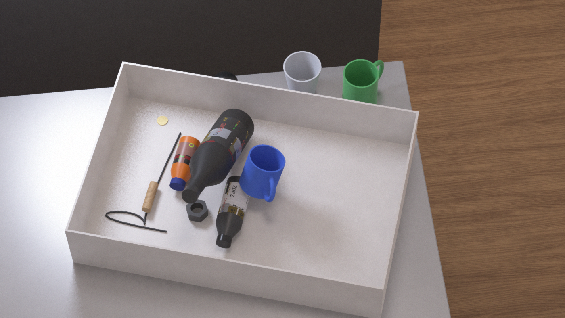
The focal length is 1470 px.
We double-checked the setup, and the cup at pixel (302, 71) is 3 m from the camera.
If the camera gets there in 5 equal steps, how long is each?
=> 0.6 m
